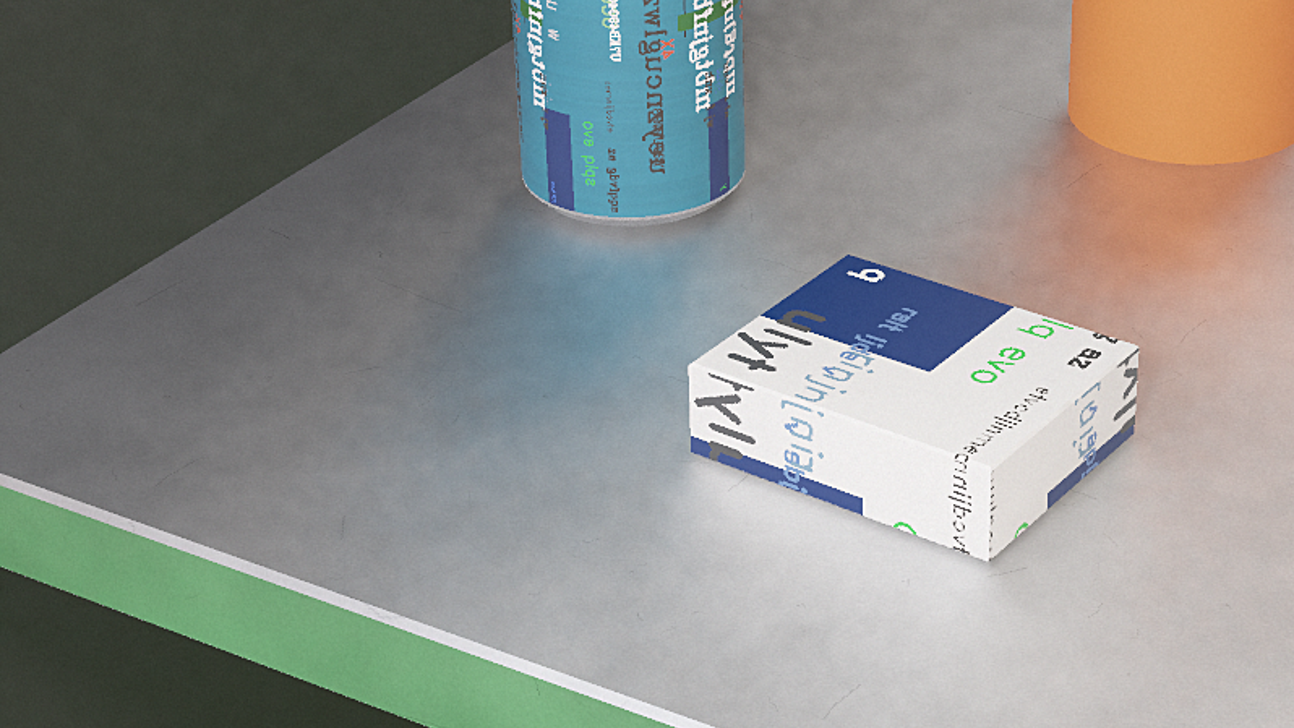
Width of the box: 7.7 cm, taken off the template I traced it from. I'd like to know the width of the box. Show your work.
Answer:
Actual size: about 7.7 cm, as given
There's nothing to calculate: the width is 7.7 cm.
